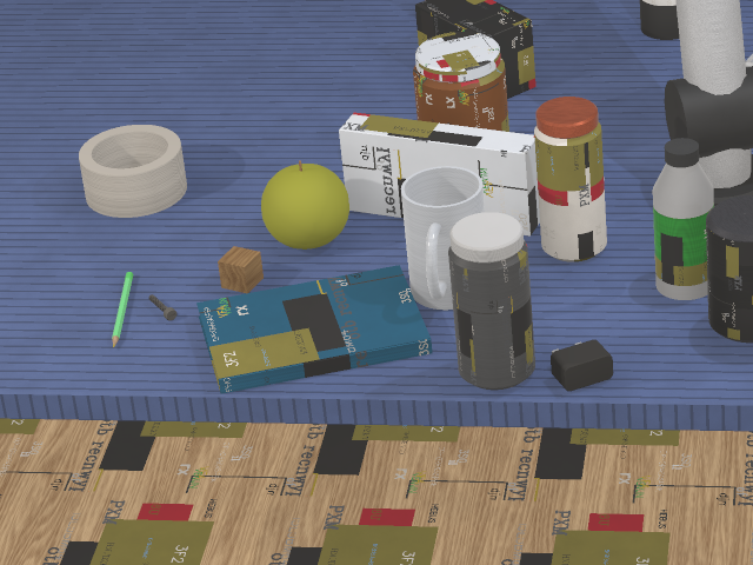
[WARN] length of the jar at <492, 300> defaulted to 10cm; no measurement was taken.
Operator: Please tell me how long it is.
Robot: Roughly 15cm at its longest.
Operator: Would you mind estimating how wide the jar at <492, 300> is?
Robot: I'd say 7cm.
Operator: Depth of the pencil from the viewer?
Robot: 239cm, roughly.
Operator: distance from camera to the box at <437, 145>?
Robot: The depth is 243cm.
